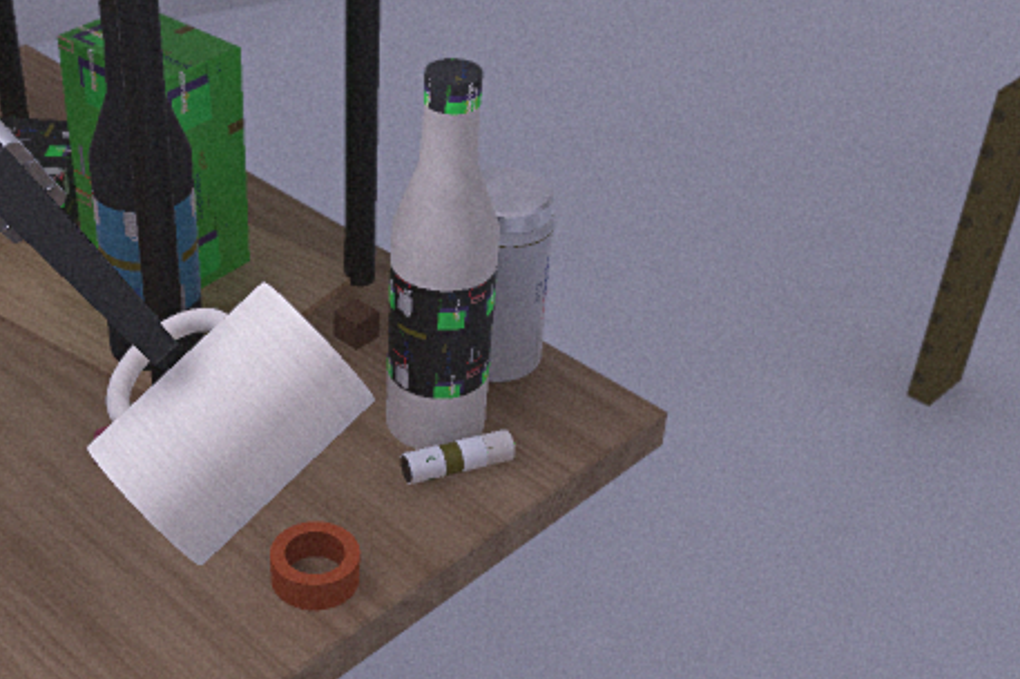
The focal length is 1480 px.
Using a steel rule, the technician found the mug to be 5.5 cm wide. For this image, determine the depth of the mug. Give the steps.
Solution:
Real size ≈ 5.5 cm, as given
Endpoints: (175, 365), (287, 483)
Apparent size = √((287 − 175)² + (483 − 365)²) = 163 px
Depth = focal length × real size / apparent size = 1480 × 5.5 / 163 = 49.9 cm
